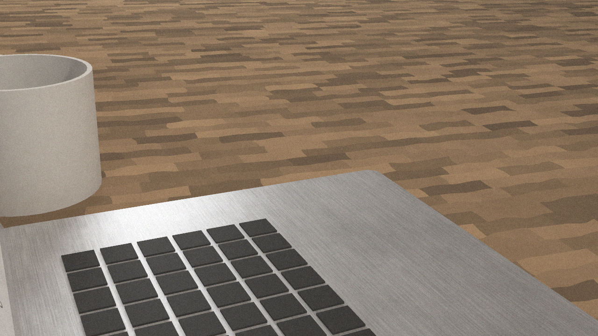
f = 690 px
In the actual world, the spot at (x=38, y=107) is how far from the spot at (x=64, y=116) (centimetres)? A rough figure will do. Around 2 centimeters
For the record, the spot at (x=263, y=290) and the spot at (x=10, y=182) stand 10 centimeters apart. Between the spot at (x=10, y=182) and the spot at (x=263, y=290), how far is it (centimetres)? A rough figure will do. 10 centimeters
